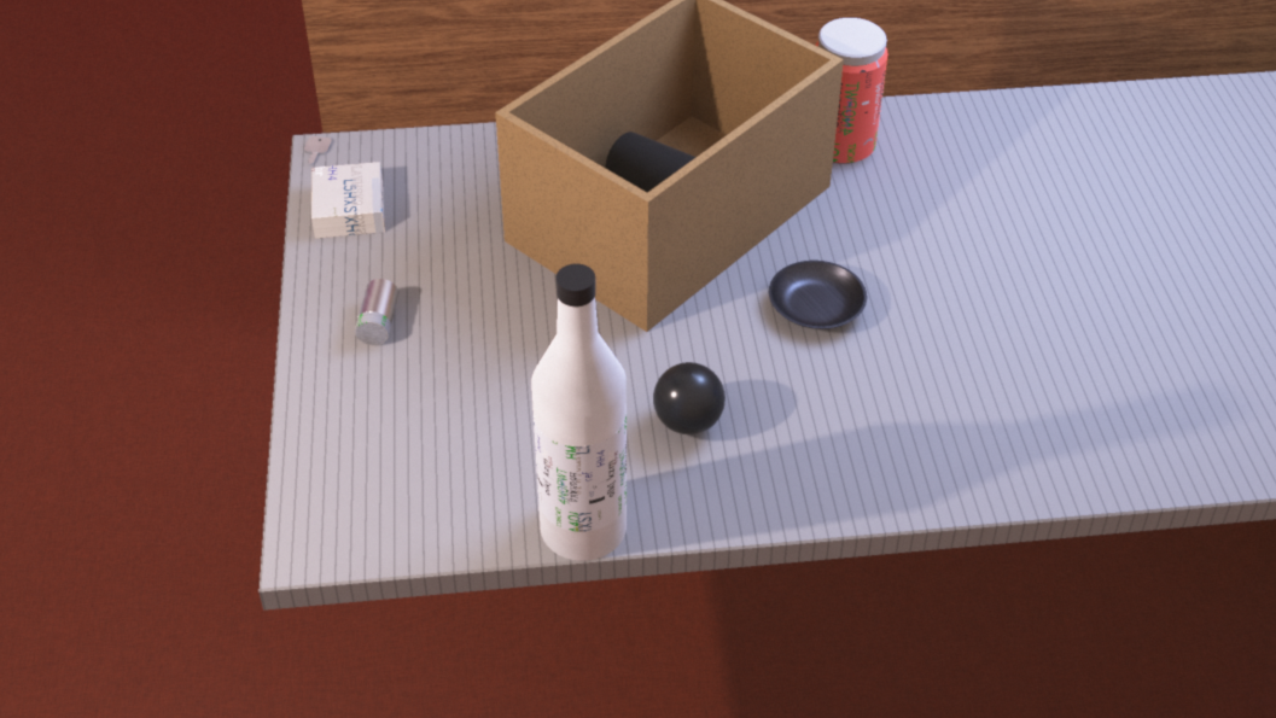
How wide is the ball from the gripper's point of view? Approximately 0.2 ft.
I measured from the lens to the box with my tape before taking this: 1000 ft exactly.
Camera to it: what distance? It looks closer to 5.7 ft, so I'd double-check that 1000 ft.
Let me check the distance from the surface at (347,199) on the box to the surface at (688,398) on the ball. About 1.5 ft apart.
